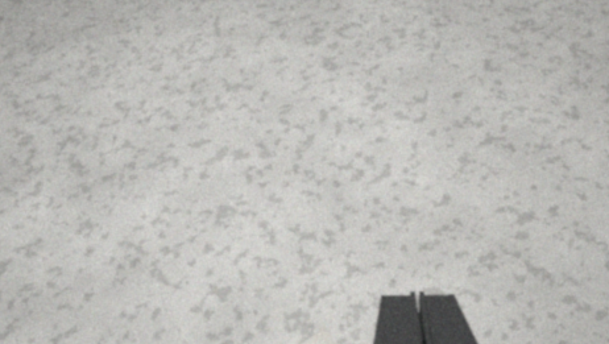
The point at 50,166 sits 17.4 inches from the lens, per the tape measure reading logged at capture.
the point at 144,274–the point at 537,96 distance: 12.8 inches.
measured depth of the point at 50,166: 17.4 inches.
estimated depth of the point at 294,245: 13.4 inches.
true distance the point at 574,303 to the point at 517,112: 6.8 inches.
